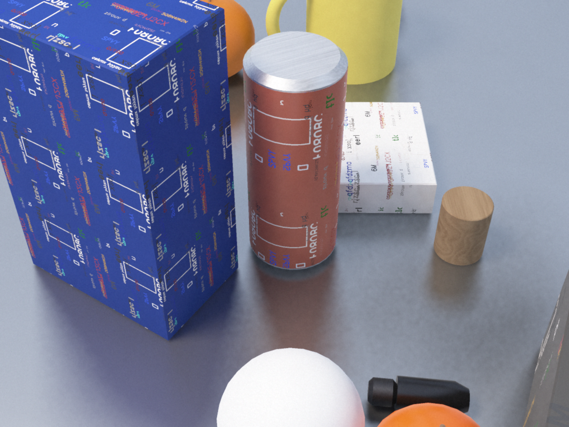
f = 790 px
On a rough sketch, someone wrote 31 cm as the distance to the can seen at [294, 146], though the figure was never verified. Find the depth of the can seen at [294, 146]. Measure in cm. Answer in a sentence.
Along the camera's viewing axis, the can seen at [294, 146] is 40.2 cm out.
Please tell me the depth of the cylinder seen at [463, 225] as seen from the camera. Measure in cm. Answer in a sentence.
The distance between the lens and the cylinder seen at [463, 225] is 45.1 cm.
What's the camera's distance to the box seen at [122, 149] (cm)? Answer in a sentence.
The z-distance from the camera to the box seen at [122, 149] is 34.7 cm.
